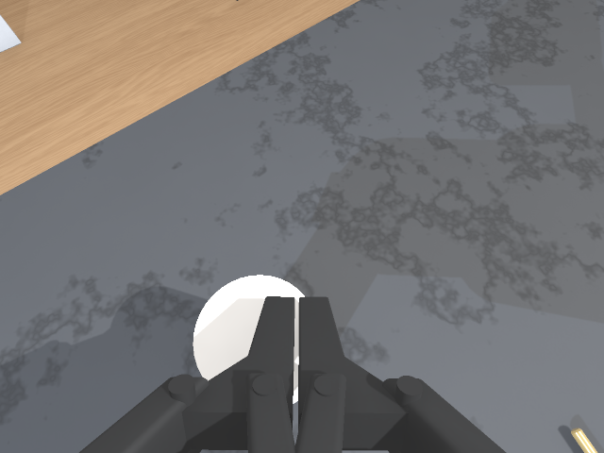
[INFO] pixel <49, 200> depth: 201 mm.
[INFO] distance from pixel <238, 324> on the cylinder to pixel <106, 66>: 1318 mm.
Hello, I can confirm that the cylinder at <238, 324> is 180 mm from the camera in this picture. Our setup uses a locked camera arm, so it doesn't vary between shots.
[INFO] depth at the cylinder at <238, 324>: 180 mm.
